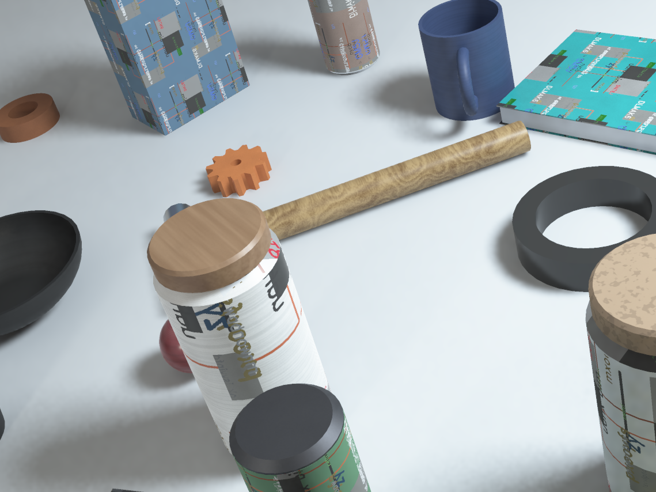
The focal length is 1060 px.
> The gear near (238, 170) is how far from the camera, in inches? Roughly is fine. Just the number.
35
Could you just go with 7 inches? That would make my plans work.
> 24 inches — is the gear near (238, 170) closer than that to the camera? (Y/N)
N
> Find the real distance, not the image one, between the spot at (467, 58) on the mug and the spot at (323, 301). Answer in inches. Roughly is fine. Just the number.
9
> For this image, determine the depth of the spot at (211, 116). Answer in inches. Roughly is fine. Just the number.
39
